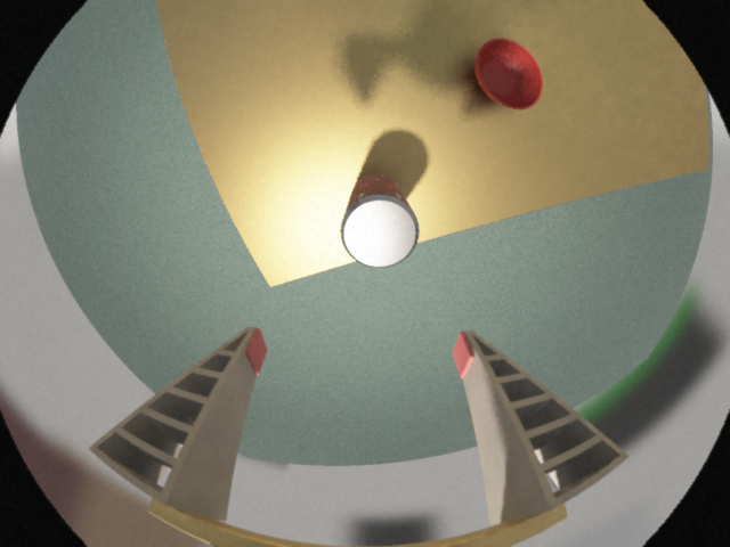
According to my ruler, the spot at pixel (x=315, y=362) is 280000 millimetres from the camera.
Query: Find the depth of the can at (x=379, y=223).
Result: ~189 millimetres.
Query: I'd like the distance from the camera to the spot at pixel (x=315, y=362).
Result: It looks closer to 1714 millimetres, so I'd double-check that 280000 millimetres.
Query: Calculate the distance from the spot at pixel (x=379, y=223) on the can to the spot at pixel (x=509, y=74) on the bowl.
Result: ~274 millimetres.
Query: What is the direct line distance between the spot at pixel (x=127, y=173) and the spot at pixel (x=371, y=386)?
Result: ~2450 millimetres.
